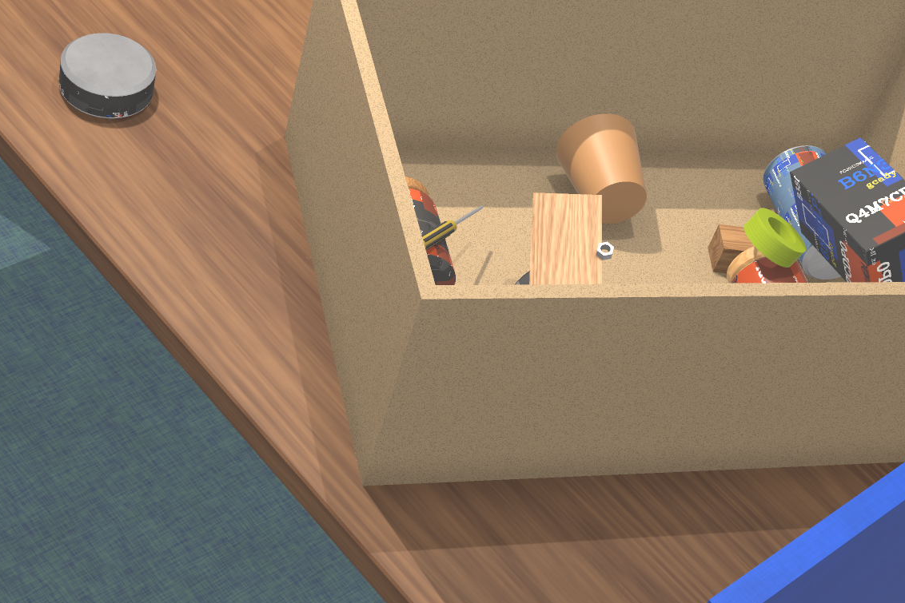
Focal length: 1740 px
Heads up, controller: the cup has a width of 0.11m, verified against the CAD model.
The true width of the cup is 0.11m.
